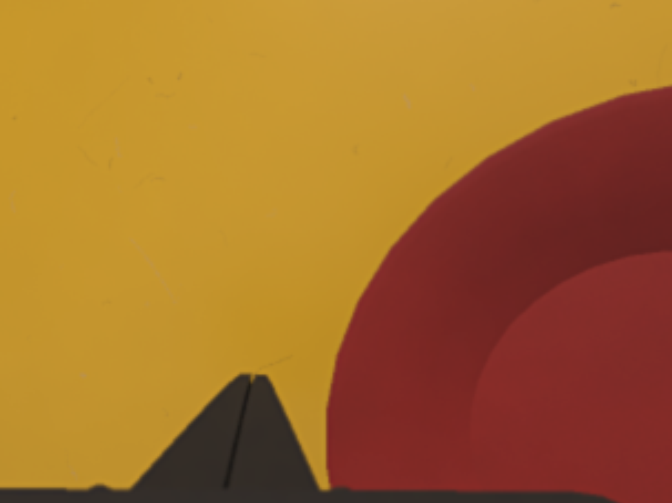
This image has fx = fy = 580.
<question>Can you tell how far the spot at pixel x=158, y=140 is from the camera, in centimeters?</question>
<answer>Depth: 15 cm.</answer>
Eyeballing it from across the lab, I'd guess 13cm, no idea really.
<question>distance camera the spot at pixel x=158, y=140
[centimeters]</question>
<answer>Roughly 15 cm.</answer>
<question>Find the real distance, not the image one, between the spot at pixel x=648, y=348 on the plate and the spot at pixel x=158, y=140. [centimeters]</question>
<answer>My estimate is 13 cm.</answer>
